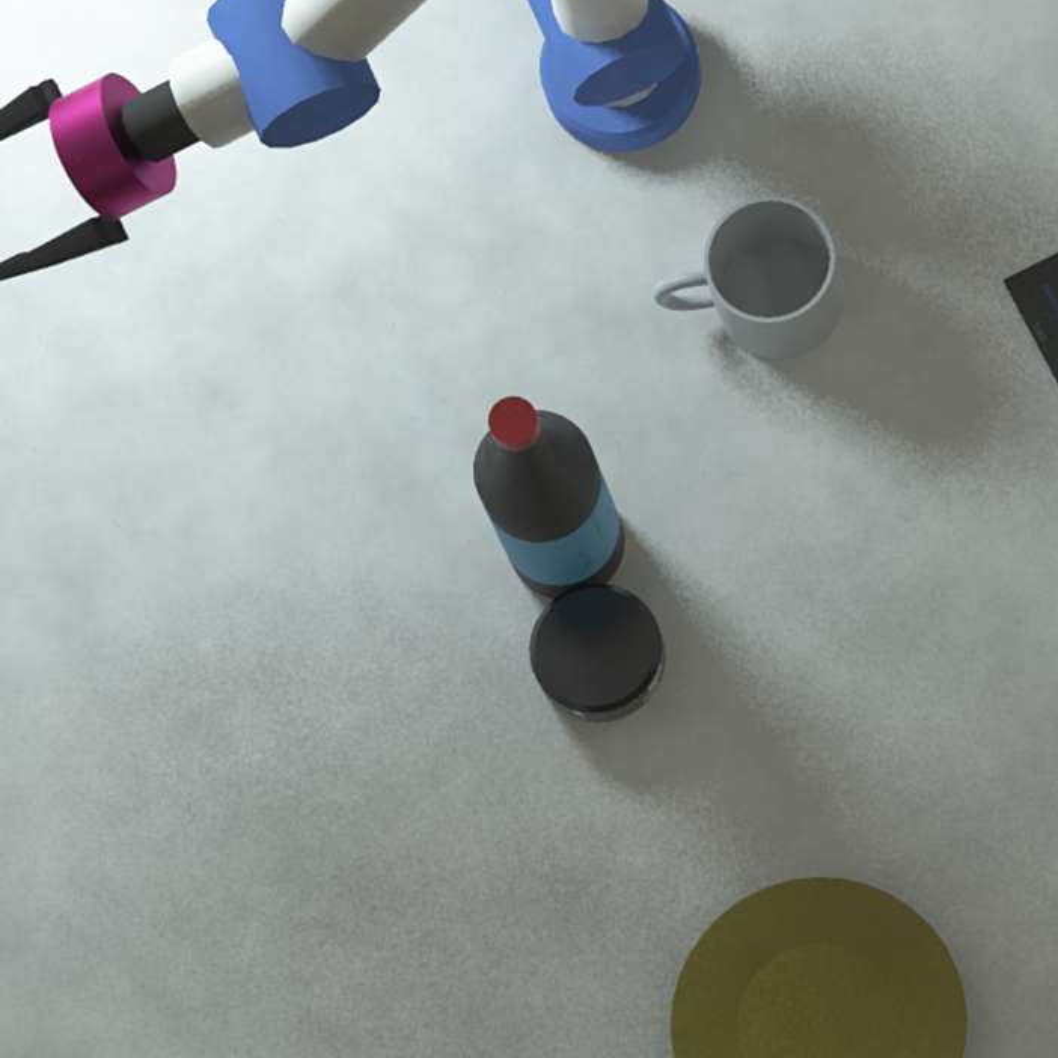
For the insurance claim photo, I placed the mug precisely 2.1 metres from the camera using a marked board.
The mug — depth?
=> It's 2.1 metres, as stated.
